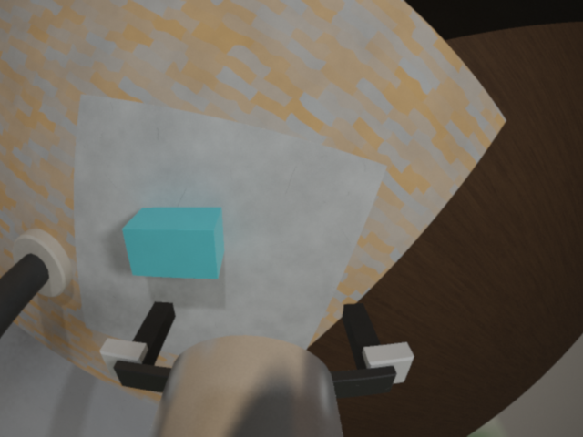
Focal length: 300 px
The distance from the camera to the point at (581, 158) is 1299 mm.
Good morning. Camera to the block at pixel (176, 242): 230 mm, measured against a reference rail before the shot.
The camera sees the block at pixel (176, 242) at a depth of 230 mm.
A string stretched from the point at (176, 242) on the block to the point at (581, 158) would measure 2431 mm.
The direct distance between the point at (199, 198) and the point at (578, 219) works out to 2645 mm.
